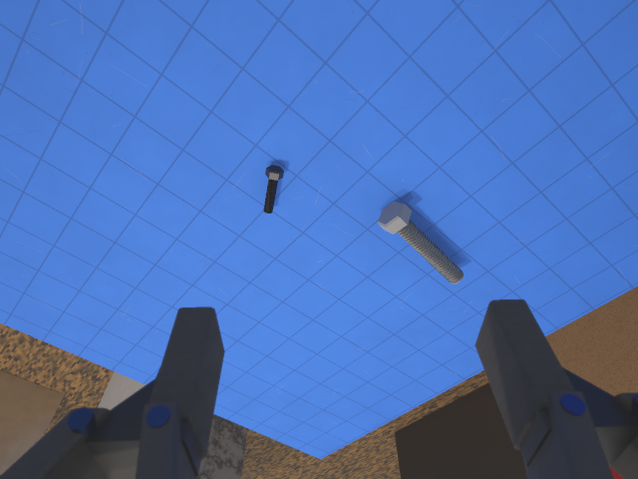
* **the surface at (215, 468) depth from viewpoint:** 1435 millimeters
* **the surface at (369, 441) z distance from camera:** 2379 millimeters
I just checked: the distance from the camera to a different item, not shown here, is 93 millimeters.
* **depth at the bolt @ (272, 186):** 345 millimeters
